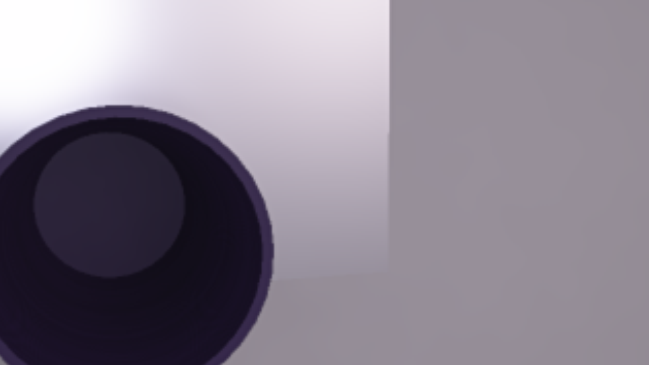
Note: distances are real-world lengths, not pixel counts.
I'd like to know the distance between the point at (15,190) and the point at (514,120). Straight line: 0.179 meters.
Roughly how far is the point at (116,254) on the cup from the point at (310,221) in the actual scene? 0.068 meters
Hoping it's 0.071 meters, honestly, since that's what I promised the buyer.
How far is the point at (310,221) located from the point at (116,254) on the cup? Just about 0.068 meters.
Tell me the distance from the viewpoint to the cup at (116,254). About 0.319 meters.
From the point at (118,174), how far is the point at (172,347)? The distance is about 0.073 meters.
